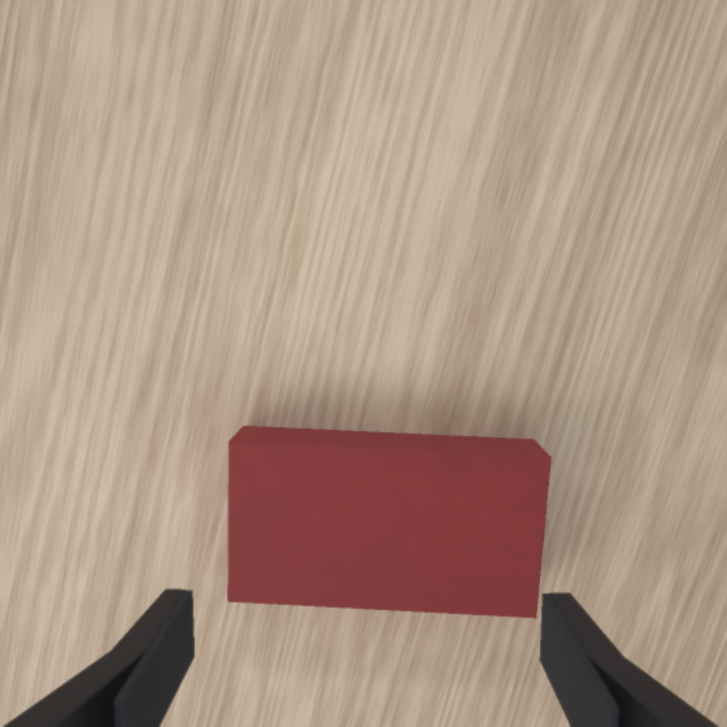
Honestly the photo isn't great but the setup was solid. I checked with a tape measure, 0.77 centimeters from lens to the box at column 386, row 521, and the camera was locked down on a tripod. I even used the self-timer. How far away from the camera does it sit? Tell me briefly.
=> 0.77 centimeters can't be right. It looks like about 18 centimeters.
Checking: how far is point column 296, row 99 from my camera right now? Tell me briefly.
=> Estimated at 18.3 centimeters.
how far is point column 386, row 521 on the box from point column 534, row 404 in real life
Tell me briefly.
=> I get 6.5 centimeters.
